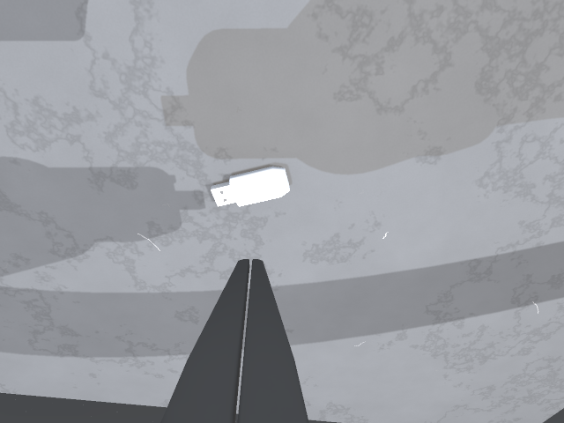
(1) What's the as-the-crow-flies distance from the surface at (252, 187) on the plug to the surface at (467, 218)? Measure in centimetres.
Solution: 14 centimetres
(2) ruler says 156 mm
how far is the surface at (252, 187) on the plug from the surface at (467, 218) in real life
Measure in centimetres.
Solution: 15.6 centimetres
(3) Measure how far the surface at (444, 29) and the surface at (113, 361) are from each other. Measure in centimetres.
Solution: 37.5 centimetres
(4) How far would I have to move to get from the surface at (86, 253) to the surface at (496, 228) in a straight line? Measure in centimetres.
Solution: 30.1 centimetres
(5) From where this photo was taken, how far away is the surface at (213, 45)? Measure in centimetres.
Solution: 17.6 centimetres
